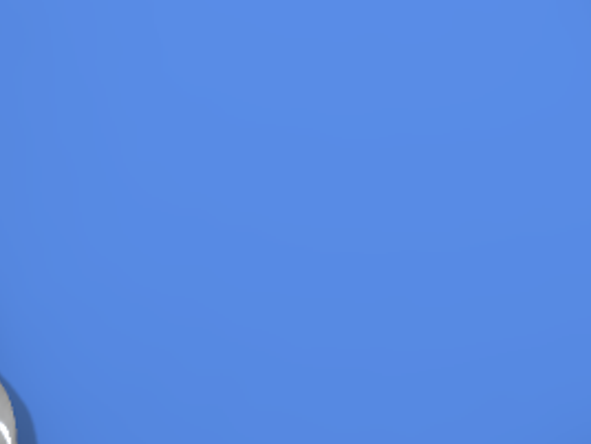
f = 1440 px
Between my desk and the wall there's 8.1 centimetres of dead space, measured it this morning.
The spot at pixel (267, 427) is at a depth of 14 centimetres.
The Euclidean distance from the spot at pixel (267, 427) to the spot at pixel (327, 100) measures 3 centimetres.
